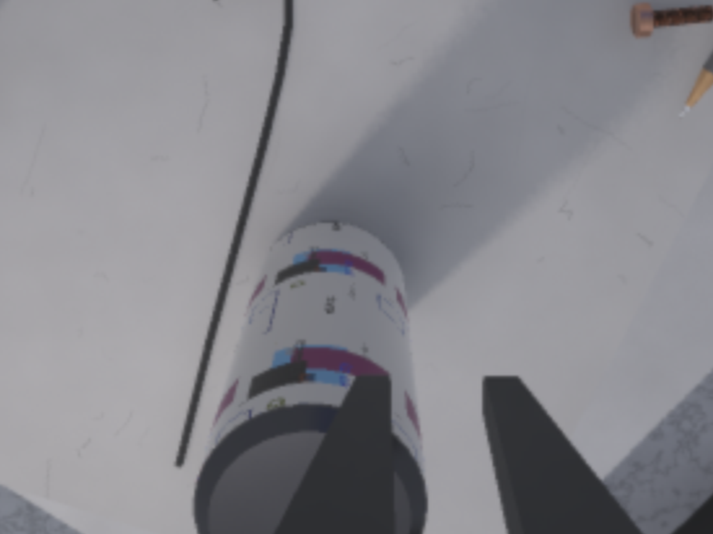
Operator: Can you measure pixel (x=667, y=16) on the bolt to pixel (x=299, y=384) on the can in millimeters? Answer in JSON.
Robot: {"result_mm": 176}
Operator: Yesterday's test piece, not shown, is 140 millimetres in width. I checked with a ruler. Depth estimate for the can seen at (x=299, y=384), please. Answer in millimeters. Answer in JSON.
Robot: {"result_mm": 214}
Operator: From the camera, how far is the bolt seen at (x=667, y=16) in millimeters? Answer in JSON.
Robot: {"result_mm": 291}
